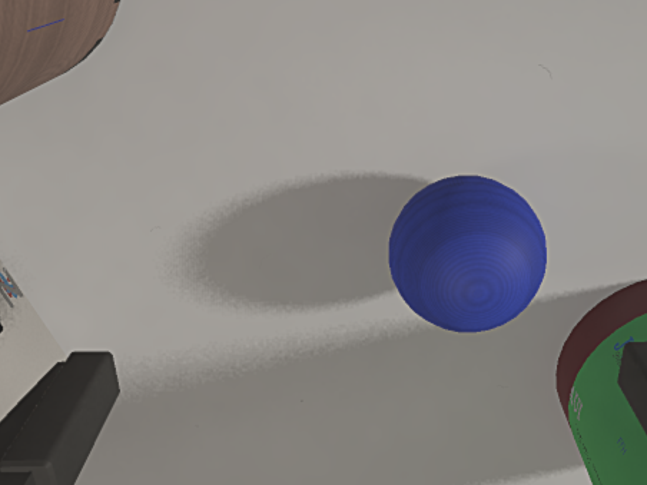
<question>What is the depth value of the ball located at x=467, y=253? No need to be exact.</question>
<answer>6 inches.</answer>
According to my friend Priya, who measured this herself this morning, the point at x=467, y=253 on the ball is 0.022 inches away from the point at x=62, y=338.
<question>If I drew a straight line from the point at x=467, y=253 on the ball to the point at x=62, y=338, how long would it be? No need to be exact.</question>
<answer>Roughly 5 inches. The 0.022 inches figure must have the wrong number or unit.</answer>
